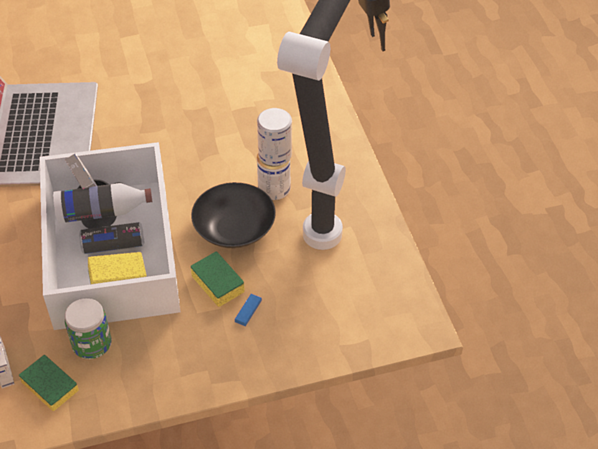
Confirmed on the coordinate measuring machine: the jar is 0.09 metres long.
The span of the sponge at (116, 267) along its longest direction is 0.08 metres.
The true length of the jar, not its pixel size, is 0.09 metres.
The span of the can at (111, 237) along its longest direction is 0.1 metres.
